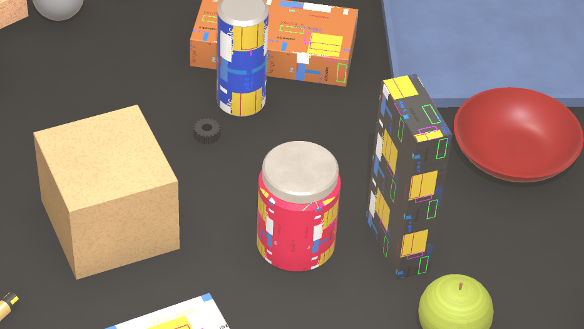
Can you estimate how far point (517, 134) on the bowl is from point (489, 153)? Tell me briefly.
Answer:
4cm or so.
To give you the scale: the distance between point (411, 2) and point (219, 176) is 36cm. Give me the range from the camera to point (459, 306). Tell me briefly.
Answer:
The camera is 132cm from point (459, 306).
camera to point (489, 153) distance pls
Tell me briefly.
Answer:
The depth is 154cm.
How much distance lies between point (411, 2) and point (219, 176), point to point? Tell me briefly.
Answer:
It's 36cm.
